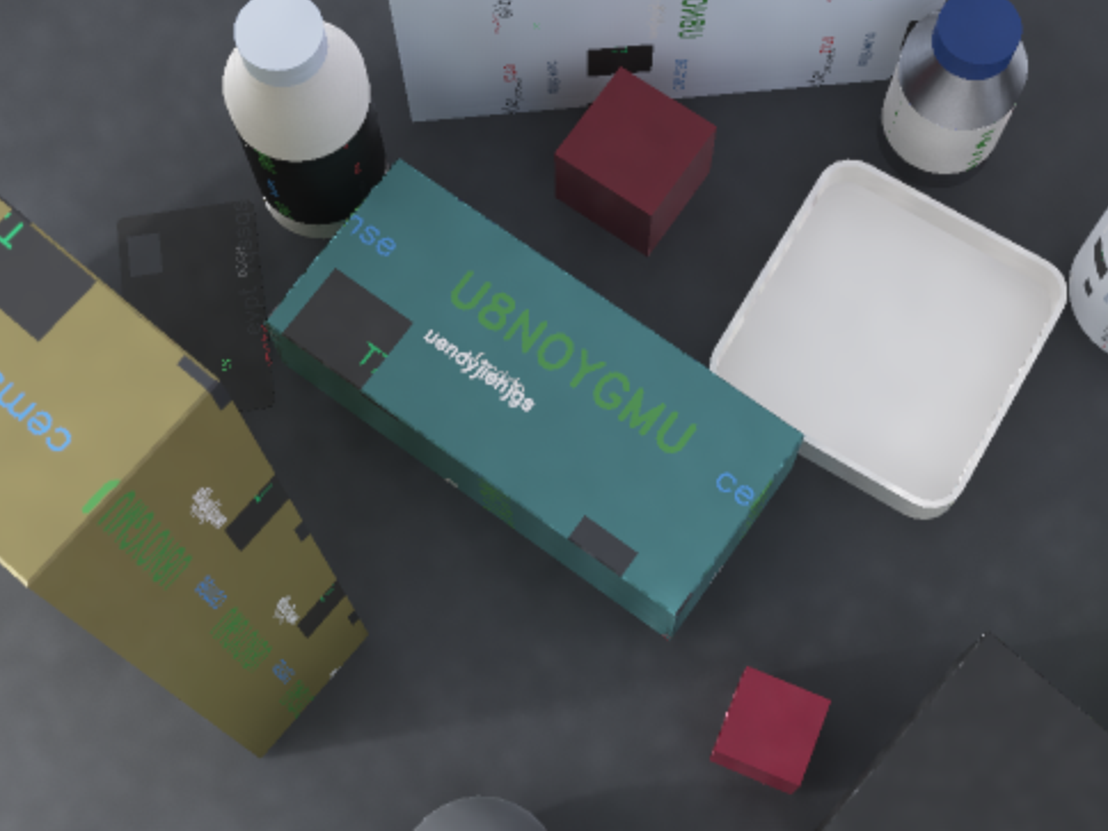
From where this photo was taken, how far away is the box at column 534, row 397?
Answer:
70.7 cm
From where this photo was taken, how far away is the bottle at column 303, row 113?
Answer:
68.7 cm
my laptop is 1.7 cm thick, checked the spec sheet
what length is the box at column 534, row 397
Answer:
18.3 cm
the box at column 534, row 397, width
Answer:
8.6 cm
